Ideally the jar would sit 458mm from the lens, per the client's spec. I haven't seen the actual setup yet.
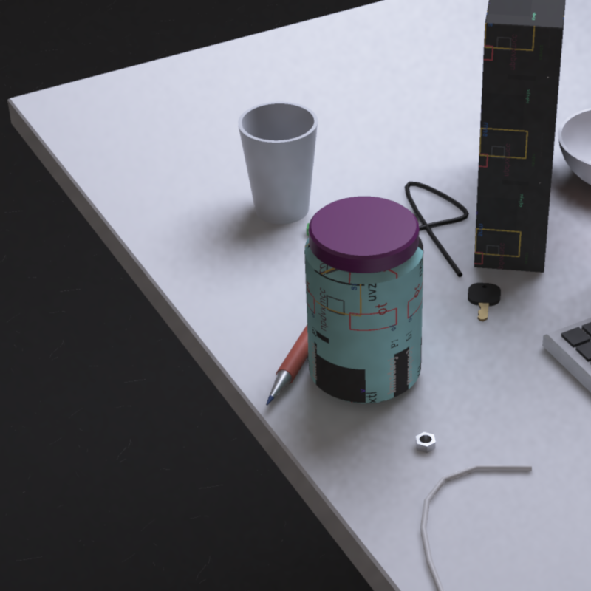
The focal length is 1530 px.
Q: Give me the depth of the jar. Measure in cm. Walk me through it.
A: Physical span ≈ 14.8 cm
Edges: (363, 196), (363, 402)
Apparent span = 402 − 196 = 206 px
Distance from the camera = focal length × physical span ÷ apparent span = 1530 × 14.8 ÷ 206 = 109.9 cm
